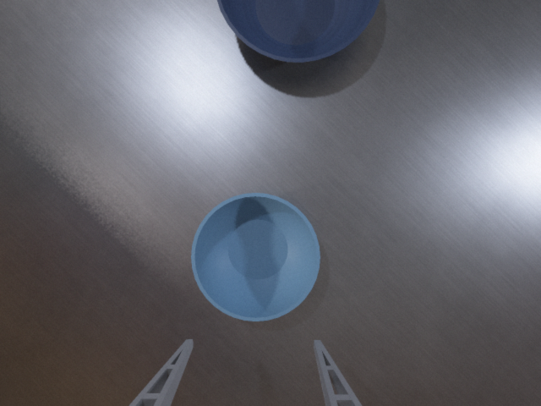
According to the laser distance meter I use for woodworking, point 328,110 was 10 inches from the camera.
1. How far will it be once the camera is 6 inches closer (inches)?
4
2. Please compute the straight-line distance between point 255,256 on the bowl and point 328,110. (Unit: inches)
6
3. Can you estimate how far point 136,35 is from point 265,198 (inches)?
7.8
